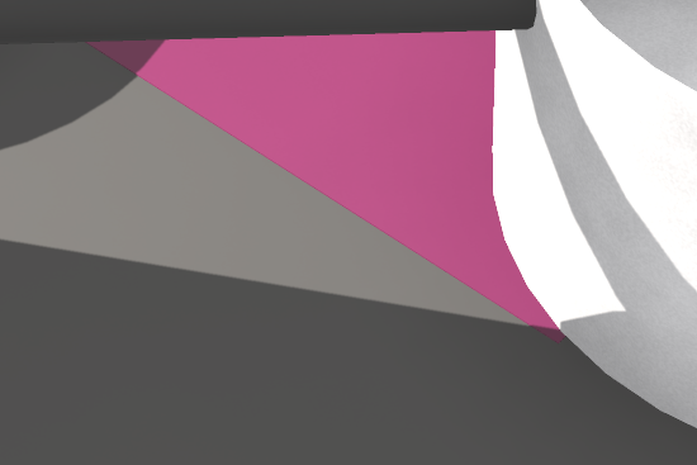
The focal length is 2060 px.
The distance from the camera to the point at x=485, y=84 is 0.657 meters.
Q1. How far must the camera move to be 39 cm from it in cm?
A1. 26.7 cm.

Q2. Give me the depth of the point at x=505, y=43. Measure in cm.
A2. 56.6 cm.

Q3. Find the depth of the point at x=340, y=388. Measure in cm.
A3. 58.2 cm.

